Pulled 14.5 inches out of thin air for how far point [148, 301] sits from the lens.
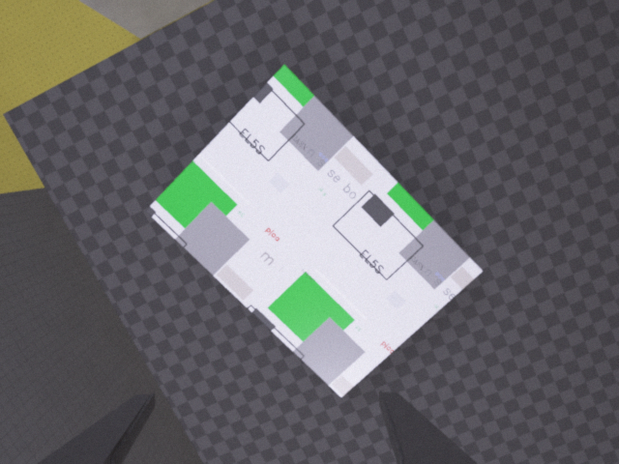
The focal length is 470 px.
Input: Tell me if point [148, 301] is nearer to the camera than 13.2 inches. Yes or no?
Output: no
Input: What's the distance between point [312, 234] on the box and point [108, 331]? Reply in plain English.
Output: Close to 27.9 inches.
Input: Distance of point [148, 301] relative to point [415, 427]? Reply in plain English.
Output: Around 17.2 inches.
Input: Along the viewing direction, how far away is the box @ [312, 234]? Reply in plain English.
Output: 16.8 inches.
